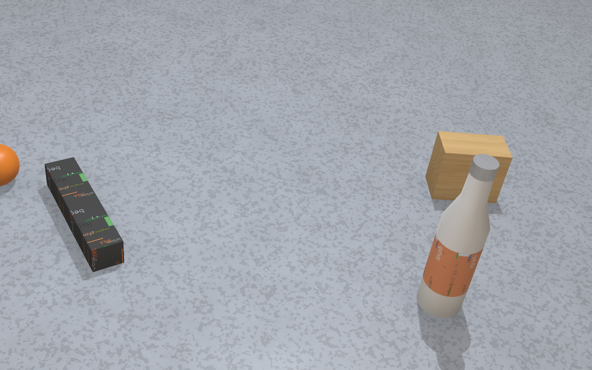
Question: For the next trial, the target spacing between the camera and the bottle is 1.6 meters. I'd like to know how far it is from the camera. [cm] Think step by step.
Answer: Actual span: about 5.8 cm
Opposite edges: (437, 227), (484, 243)
Apparent span = sqrt((484 - 437)^2 + (243 - 227)^2) = 50 px
Focal length: about 740 px
Depth = focal length * actual span / apparent span = 740 * 5.8 / 50 = 85.8 cm
